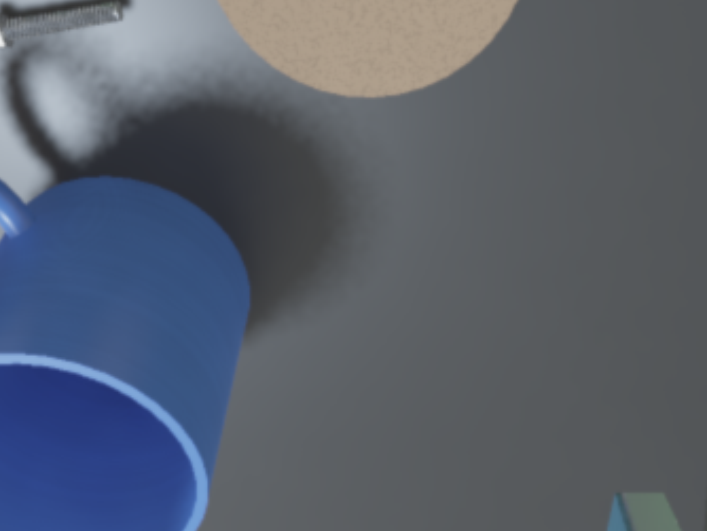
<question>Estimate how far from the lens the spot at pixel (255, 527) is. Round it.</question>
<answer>40cm.</answer>
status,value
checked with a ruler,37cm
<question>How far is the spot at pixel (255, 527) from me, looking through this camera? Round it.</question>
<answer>Depth: 37cm.</answer>
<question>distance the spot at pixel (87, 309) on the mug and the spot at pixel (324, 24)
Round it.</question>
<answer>10cm</answer>
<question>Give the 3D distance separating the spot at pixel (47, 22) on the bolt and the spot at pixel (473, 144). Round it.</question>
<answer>Straight line: 12cm.</answer>
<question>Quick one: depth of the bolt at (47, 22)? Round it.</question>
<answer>That's 25cm.</answer>
